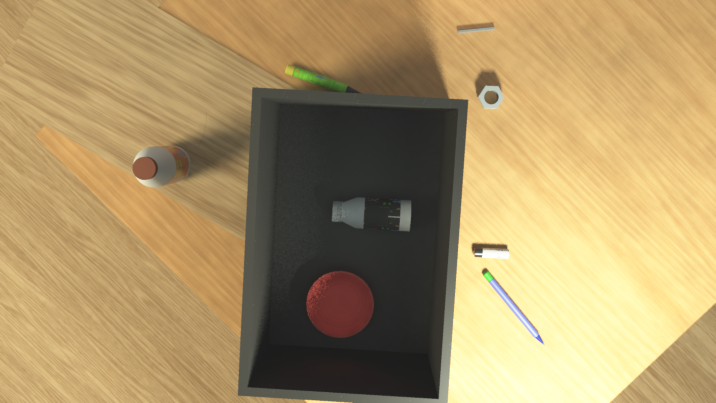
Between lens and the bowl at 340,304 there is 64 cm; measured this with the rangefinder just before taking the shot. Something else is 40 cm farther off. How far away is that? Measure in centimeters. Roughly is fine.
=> 104 cm
